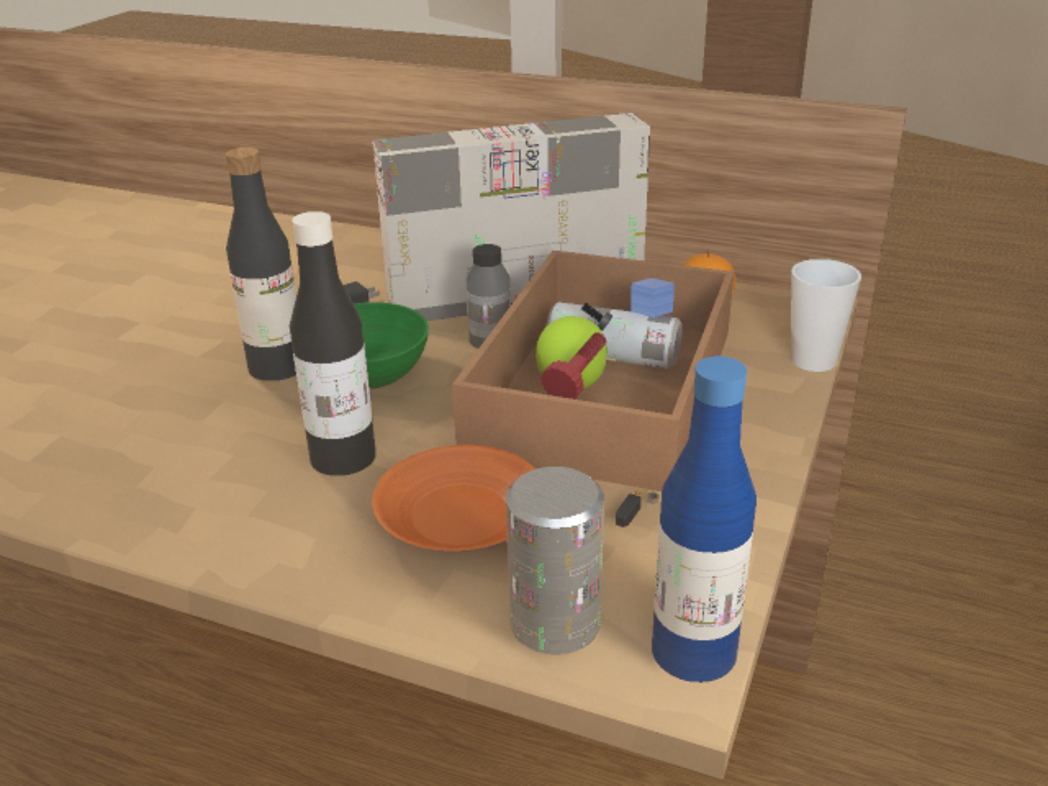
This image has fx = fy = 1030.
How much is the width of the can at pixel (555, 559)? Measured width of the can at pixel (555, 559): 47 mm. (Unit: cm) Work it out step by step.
Physical size = 4.7 cm (from the question)
Answer: 4.7 cm
